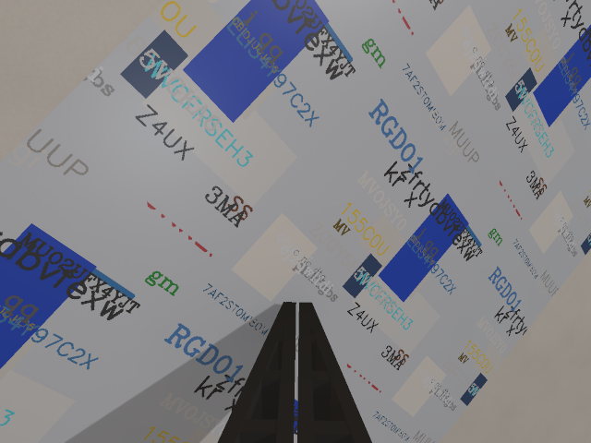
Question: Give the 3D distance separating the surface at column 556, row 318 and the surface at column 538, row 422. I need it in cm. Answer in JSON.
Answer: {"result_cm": 6.6}

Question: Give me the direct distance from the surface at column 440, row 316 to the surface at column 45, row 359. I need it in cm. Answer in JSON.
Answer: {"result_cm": 14.6}

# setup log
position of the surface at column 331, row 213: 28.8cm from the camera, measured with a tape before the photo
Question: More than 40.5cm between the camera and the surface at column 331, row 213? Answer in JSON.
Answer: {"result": false}

